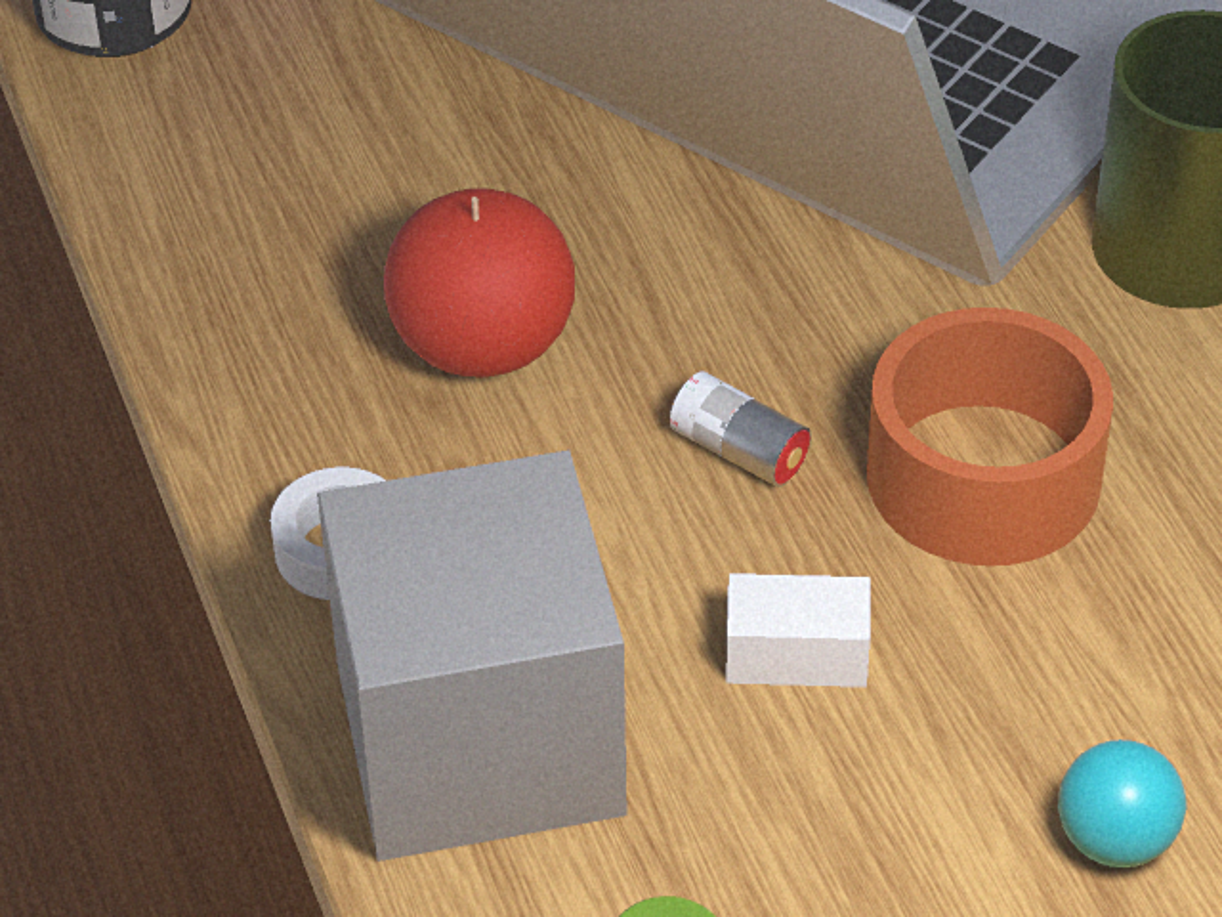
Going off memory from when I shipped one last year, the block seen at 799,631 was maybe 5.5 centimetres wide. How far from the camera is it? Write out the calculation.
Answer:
Physical span: about 5.1 cm
Opposite edges: (727, 628), (869, 632)
Span in pixels = sqrt((869 - 727)^2 + (632 - 628)^2) = 142 px
Focal length: about 3290 px
Distance = focal length * physical span / span in pixels = 3290 * 5.1 / 142 = 118.2 cm
